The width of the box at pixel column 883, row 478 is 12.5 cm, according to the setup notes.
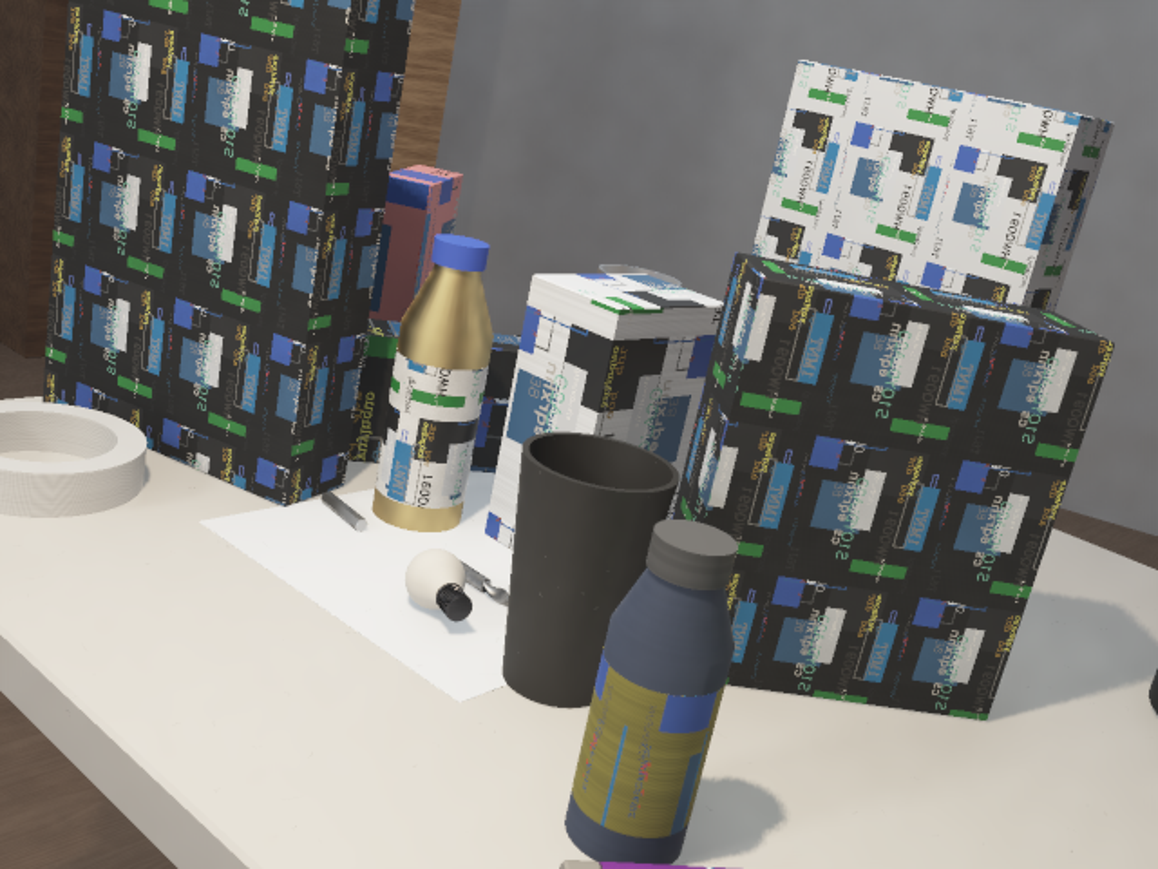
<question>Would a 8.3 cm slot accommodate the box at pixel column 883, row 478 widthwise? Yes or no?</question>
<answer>No</answer>
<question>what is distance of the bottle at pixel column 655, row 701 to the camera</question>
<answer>That's 30.3 cm.</answer>
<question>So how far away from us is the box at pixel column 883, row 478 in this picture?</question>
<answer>40.3 cm from the camera.</answer>
